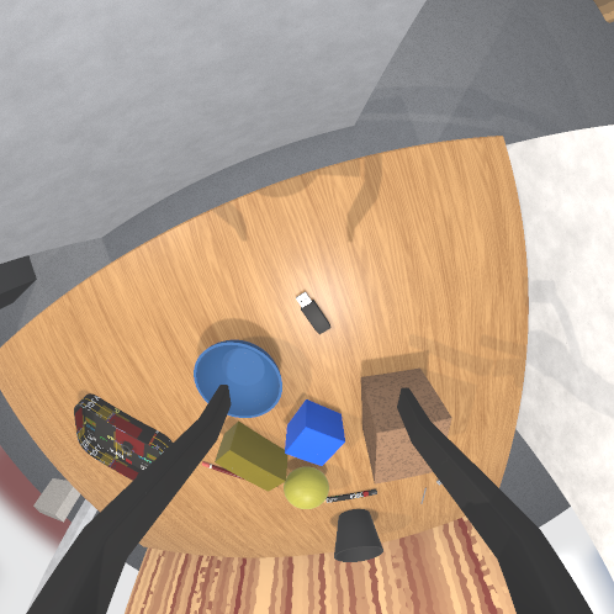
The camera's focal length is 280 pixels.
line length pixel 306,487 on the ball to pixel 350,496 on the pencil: 5.1 inches
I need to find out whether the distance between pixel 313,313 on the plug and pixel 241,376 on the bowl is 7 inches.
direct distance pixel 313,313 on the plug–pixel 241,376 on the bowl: 4.6 inches
